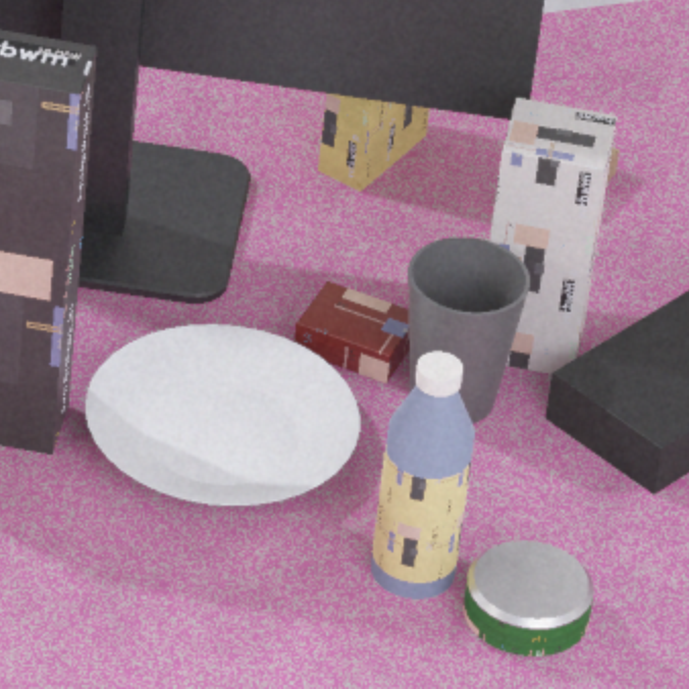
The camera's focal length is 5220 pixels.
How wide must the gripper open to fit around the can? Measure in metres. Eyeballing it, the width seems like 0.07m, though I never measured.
0.08m
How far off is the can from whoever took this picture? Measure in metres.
3.47m
